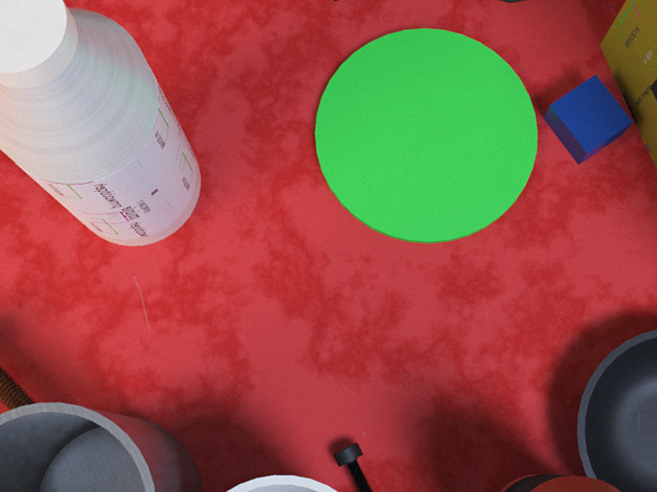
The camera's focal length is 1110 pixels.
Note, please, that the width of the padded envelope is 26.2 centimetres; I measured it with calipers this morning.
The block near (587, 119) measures 3 centimetres across.
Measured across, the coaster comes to 9.8 centimetres.
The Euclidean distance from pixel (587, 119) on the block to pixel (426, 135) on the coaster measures 7 centimetres.
